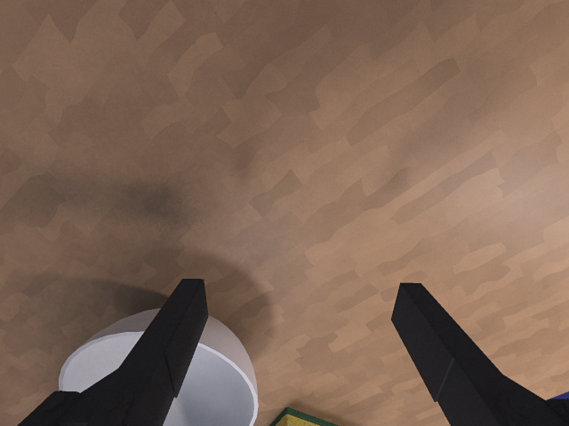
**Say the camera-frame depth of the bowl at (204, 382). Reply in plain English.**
Its depth is about 0.248m.

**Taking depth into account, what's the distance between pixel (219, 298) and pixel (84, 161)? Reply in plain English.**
They're about 0.158m apart.

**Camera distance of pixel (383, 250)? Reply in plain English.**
I'd say 0.205m.

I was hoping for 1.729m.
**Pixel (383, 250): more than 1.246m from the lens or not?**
No.

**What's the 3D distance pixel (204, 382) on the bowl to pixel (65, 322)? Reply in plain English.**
I'd say 0.152m.

